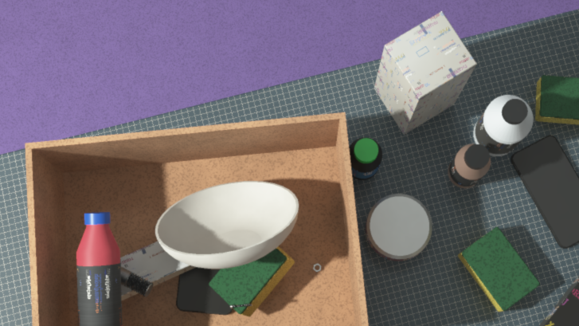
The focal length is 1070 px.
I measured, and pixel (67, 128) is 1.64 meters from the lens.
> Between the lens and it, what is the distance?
The distance between the lens and pixel (67, 128) is 1.64 meters.
